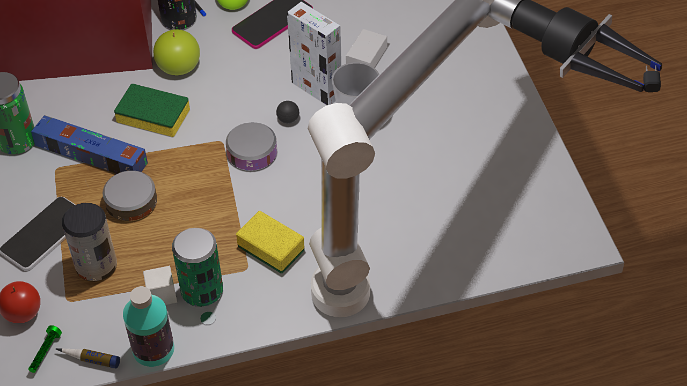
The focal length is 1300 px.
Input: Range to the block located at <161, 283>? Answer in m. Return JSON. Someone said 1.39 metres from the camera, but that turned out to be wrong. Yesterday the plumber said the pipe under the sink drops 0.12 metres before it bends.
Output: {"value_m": 1.96}
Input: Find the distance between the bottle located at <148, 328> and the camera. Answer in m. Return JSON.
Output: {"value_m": 1.85}
